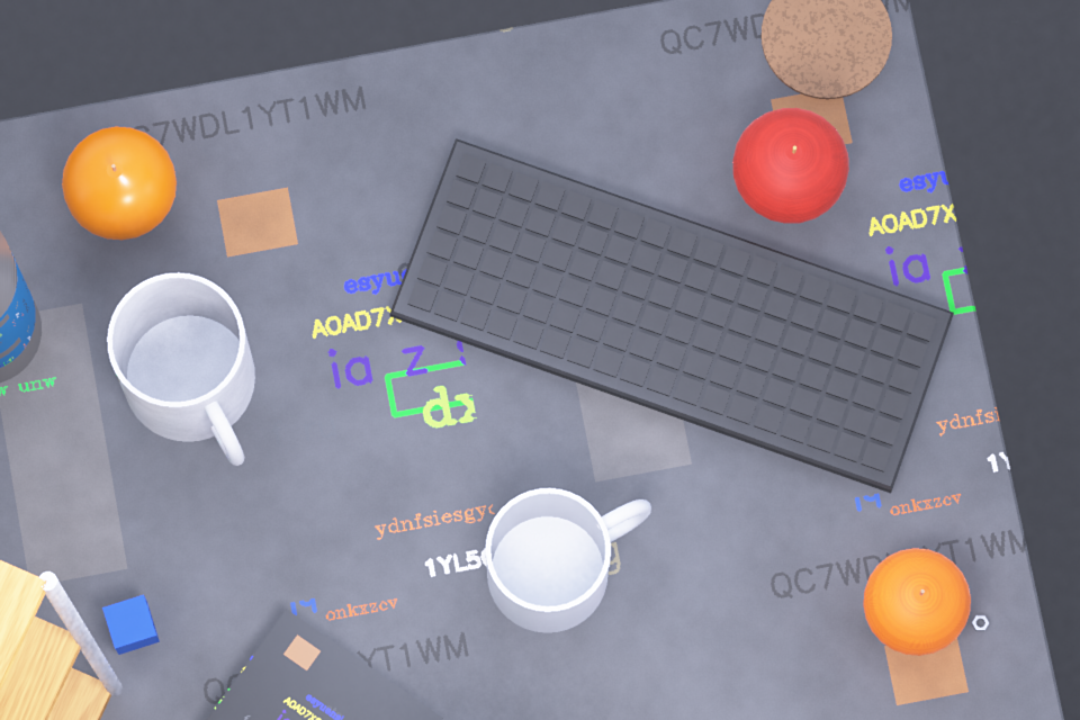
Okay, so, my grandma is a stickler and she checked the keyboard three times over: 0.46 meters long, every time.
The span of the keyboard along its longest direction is 0.46 meters.
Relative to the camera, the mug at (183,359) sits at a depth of 3.88 meters.
